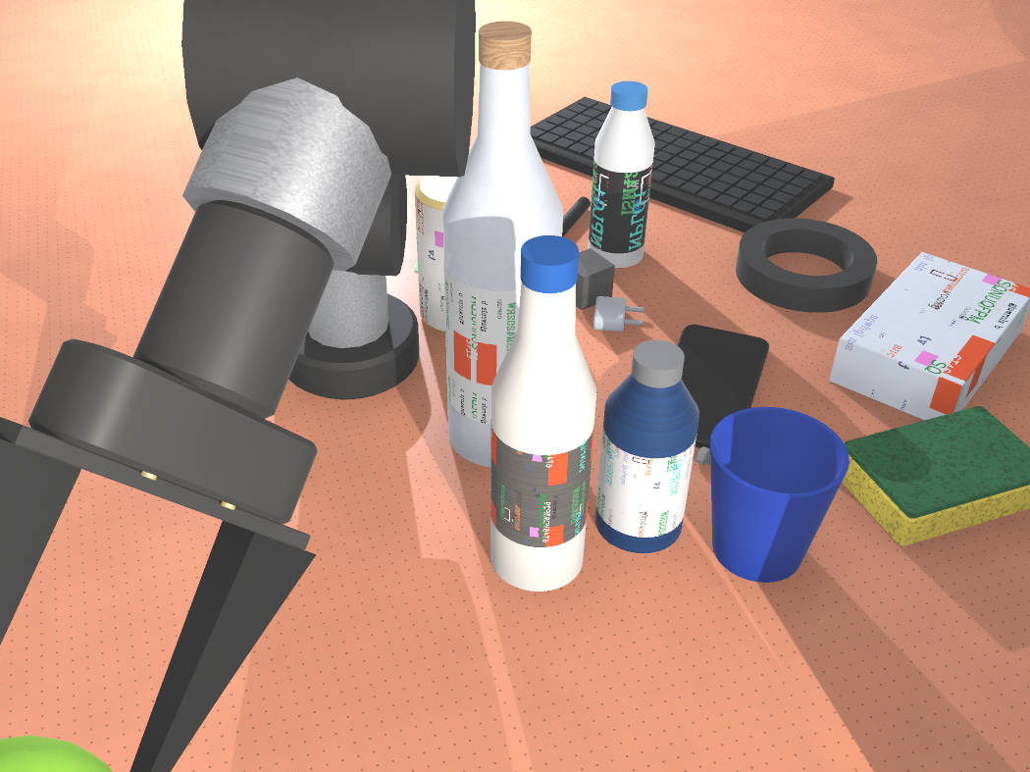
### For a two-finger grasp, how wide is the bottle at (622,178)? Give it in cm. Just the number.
4.8

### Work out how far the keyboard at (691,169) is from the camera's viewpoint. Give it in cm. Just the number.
109.5

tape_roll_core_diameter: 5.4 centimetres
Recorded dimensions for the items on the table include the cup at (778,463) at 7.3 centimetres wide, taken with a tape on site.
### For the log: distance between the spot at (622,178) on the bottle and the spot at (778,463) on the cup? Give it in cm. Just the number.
32.2

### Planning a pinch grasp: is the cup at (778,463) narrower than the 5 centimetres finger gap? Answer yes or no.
no

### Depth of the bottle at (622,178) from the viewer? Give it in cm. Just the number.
93.8

